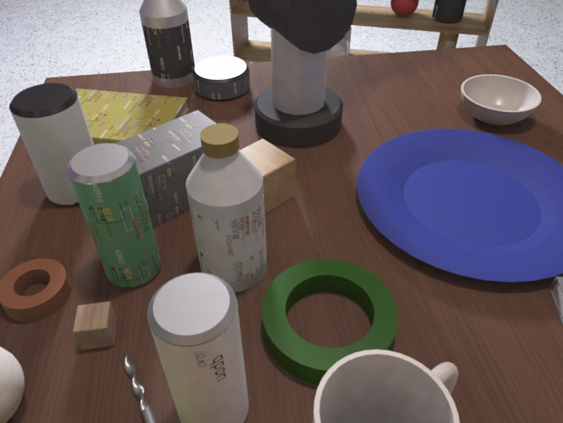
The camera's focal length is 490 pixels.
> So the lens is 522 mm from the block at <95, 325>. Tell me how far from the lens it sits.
522 mm.
